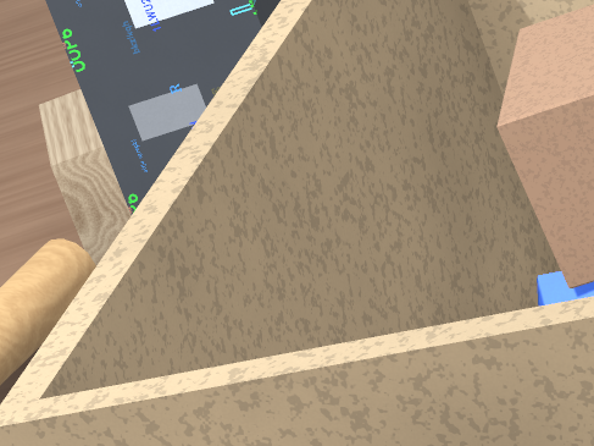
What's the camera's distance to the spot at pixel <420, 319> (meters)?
1.63 metres
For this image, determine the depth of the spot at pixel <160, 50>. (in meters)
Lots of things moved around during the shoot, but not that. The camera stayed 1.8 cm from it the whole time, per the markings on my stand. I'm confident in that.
1.8 cm can't be right. It looks like about 1.79 metres.
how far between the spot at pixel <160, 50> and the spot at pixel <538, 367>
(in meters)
0.49 metres
